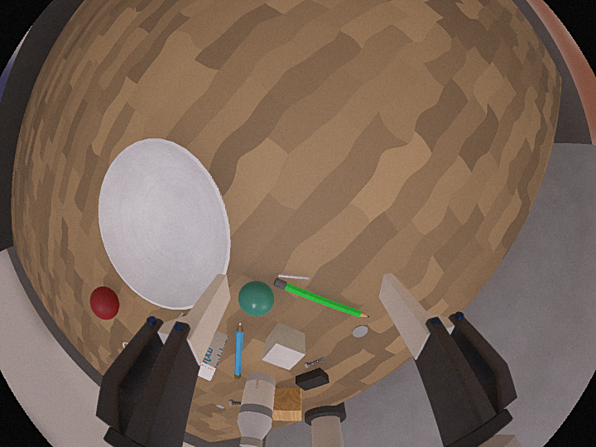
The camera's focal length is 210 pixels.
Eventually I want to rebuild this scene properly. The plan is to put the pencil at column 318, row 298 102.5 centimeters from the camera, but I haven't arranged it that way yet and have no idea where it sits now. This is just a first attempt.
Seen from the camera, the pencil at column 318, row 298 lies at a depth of 22.4 centimeters.
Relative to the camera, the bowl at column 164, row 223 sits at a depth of 20.8 centimeters.
